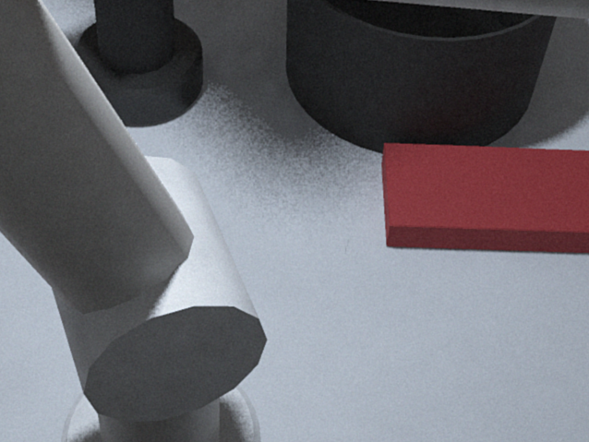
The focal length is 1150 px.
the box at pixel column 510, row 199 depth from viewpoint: 31 inches
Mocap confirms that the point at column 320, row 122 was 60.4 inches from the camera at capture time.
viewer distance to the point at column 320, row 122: 60.4 inches
